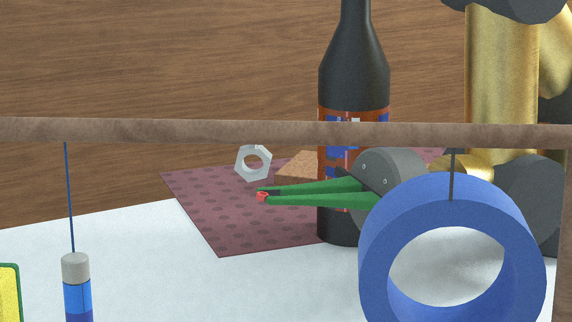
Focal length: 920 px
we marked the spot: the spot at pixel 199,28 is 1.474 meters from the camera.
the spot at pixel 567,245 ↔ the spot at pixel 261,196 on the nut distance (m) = 0.31
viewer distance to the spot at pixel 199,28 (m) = 1.474
